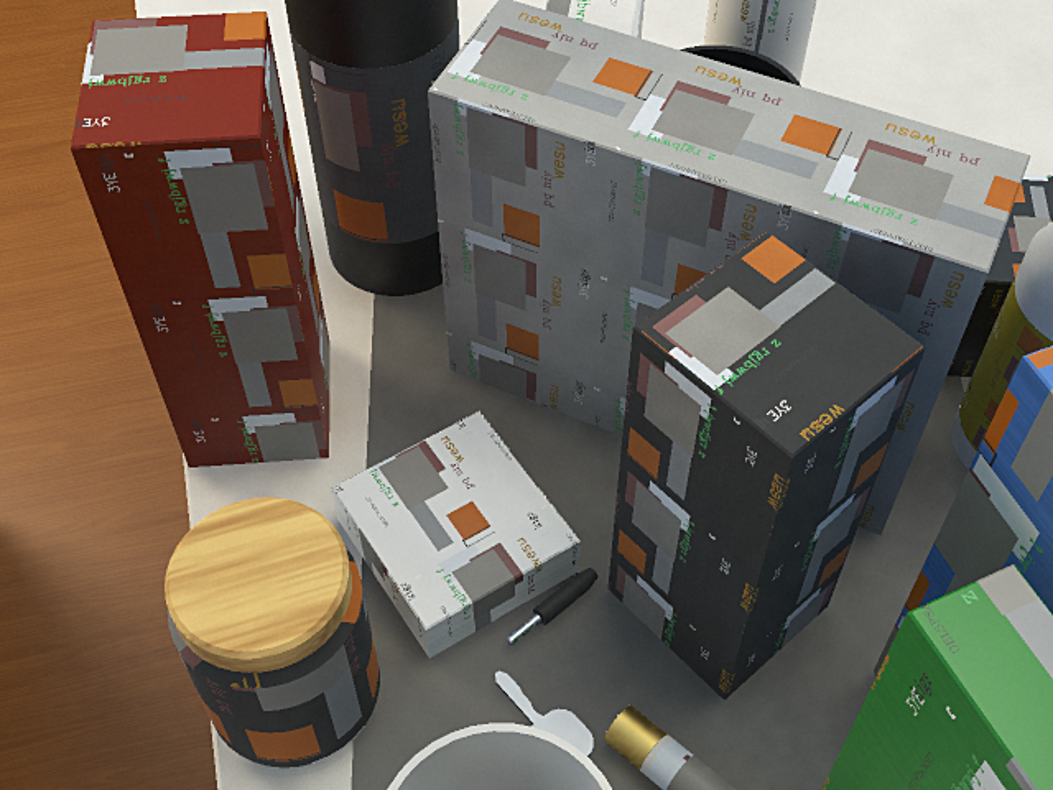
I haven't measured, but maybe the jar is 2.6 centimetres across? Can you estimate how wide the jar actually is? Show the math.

Distance ≈ 49.5 cm
Edges: (181, 655), (366, 609)
Size in pixels = √((366 - 181)² + (655 - 609)²) = 191 px
Focal length ≈ 1350 px
Actual size = distance × size in pixels / focal length = 49.5 × 191 / 1350 = 7.0 cm
